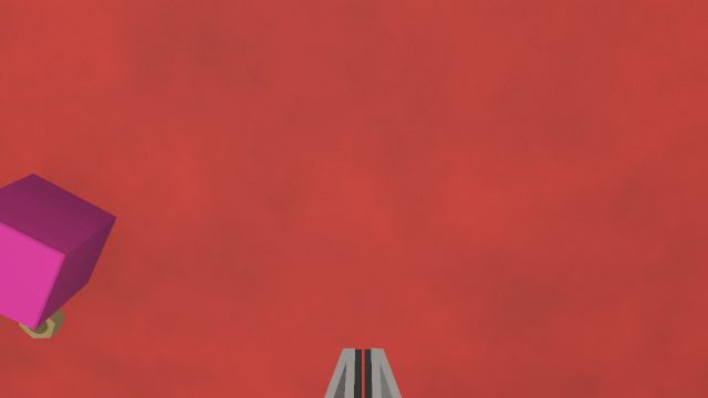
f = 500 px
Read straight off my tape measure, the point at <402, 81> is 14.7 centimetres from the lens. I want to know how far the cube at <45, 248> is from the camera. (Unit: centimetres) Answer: 13.9 centimetres.
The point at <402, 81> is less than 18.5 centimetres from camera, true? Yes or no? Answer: Yes.
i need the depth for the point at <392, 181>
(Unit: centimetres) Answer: 15.8 centimetres.
